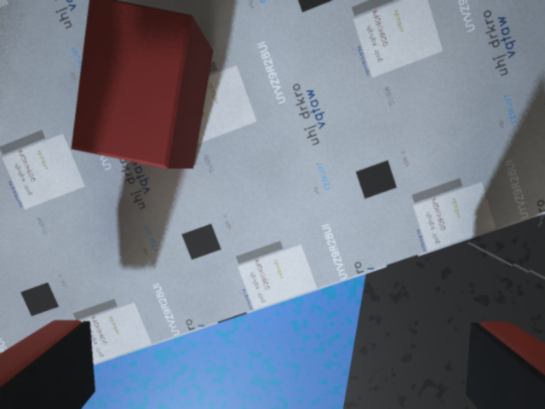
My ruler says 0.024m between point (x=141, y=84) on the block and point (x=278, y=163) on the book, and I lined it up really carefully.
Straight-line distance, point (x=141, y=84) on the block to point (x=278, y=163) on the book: 0.024m.
